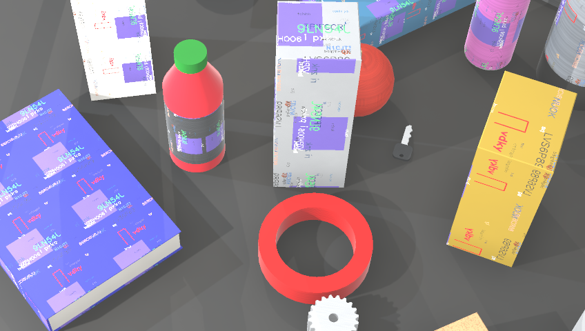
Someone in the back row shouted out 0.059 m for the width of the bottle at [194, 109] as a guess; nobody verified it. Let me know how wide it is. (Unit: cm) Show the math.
Depth: about 96.8 cm
Opposite edges: (165, 108), (222, 103)
Apparent size = sqrt((222 - 165)^2 + (108 - 103)^2) = 57 px
Focal length: about 1030 px
True size = depth * apparent size / focal length = 96.8 * 57 / 1030 = 5.4 cm
